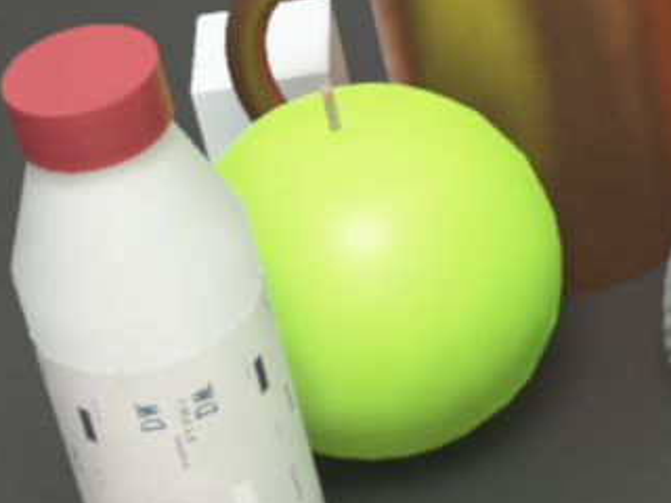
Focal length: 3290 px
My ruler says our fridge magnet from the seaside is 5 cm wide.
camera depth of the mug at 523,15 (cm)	70.2
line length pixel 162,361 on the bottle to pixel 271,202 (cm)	6.3
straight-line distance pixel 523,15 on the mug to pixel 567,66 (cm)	1.7
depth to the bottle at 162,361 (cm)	62.4
